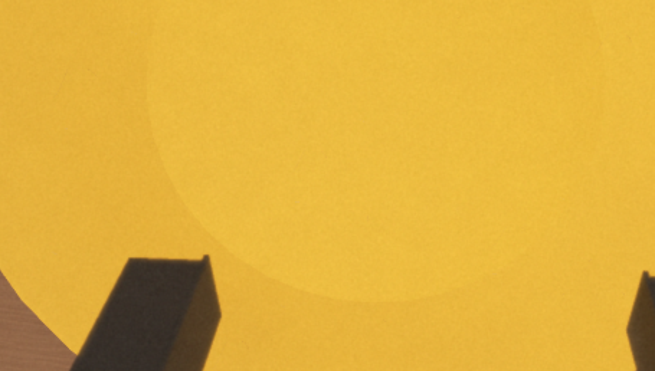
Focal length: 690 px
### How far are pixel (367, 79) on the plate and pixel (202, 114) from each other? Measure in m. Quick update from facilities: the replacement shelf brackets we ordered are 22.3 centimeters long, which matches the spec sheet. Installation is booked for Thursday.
Approximately 0.057m.

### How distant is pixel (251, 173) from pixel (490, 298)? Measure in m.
Approximately 0.1m.

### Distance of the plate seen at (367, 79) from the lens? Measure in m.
Approximately 0.23m.

